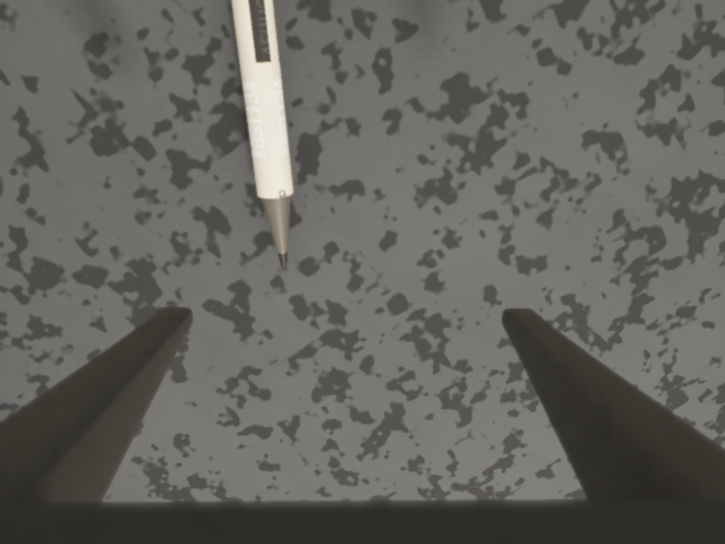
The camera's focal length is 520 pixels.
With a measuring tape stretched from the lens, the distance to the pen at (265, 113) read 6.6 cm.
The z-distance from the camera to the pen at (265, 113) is 6.6 cm.
